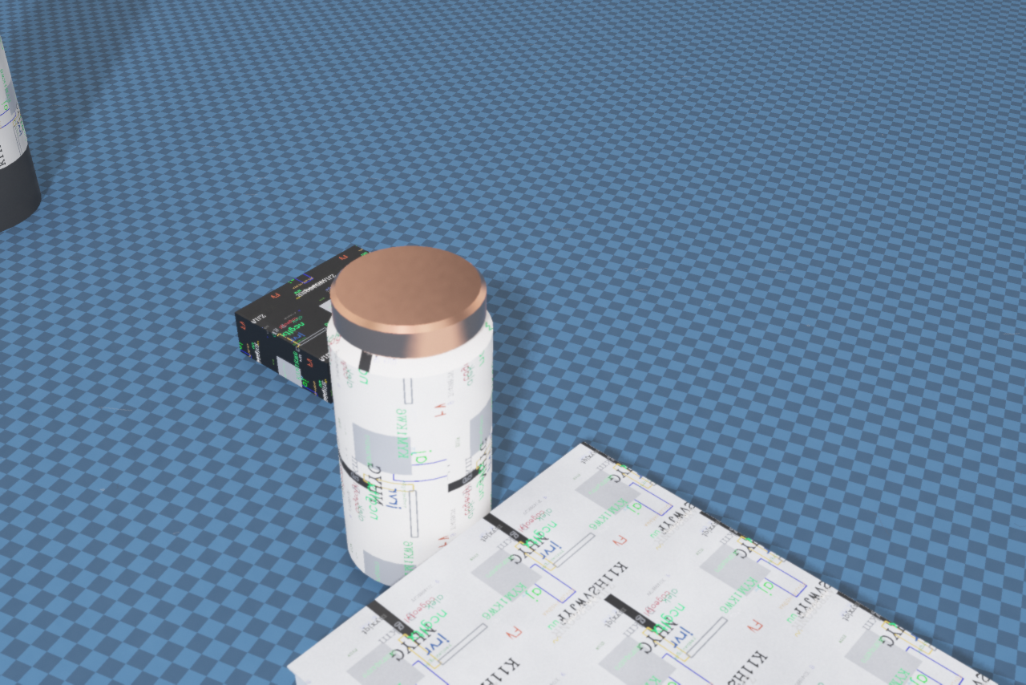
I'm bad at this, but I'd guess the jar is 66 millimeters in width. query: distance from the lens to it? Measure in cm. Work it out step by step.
Actual span ≈ 6.1 cm
Endpoints: (336, 421), (491, 407)
Apparent span = √((491 − 336)² + (421 − 407)²) = 156 px
Focal length ≈ 1130 px
Distance = focal length × actual span / apparent span = 1130 × 6.1 / 156 = 44.2 cm
